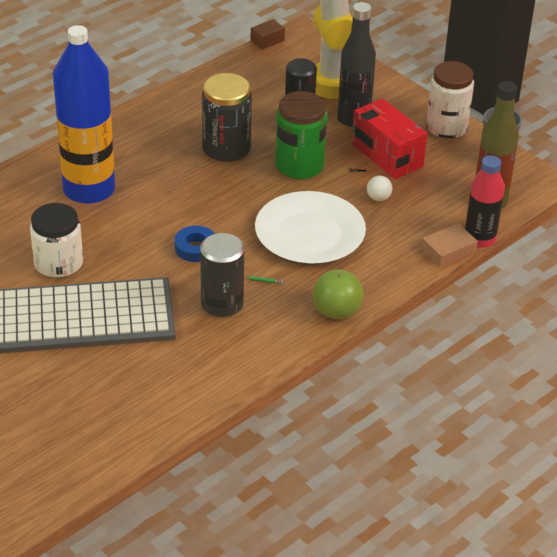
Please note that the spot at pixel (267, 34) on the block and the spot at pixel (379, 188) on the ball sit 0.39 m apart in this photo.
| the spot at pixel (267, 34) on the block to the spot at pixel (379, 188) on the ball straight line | 0.39 m |
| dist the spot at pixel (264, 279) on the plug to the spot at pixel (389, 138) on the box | 0.28 m |
